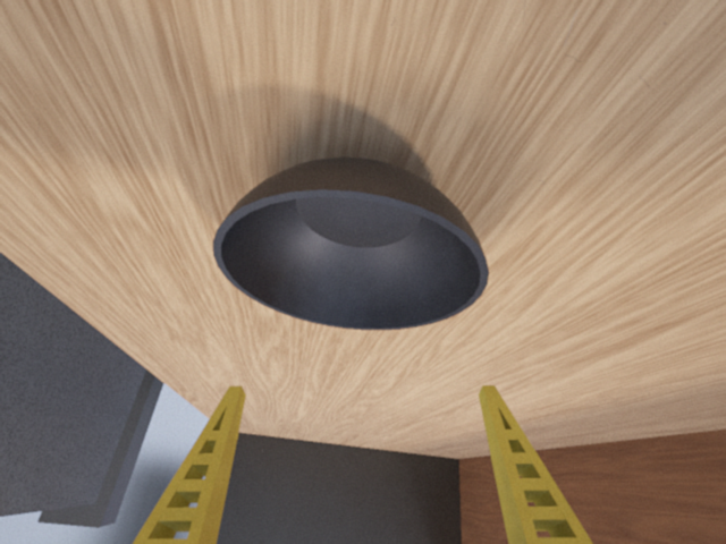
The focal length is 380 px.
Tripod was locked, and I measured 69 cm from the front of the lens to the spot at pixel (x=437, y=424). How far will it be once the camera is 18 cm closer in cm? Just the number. 51
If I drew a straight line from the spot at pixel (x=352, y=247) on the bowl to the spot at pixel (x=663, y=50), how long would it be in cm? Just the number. 13.7
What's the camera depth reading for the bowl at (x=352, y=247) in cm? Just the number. 19.6
